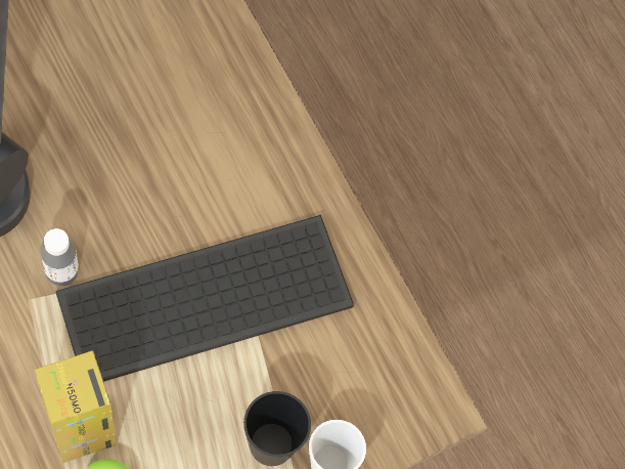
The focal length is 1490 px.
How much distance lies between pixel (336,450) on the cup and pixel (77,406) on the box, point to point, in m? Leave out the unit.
0.37
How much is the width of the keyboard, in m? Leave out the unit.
0.13
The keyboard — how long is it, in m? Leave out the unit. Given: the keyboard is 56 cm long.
0.56
